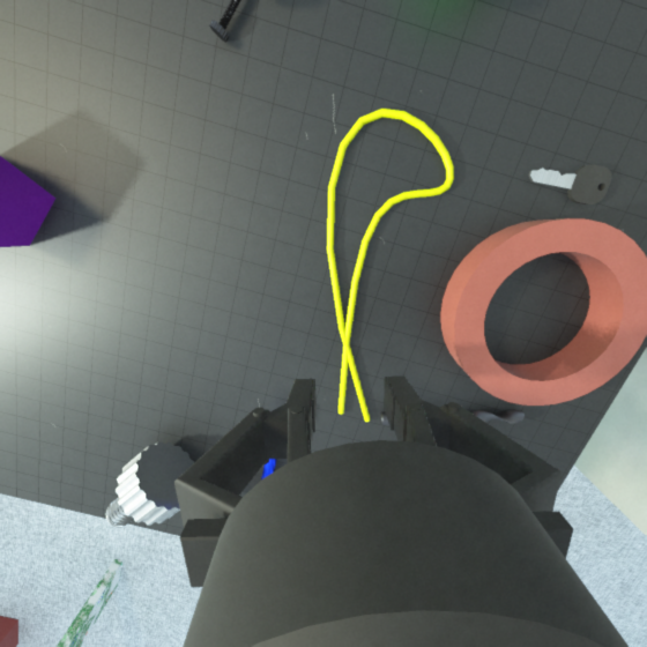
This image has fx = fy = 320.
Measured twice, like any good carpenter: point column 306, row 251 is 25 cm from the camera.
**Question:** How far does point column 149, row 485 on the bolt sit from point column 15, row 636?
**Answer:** Approx. 325.2 cm.

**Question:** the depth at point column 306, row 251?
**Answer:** 25 cm.

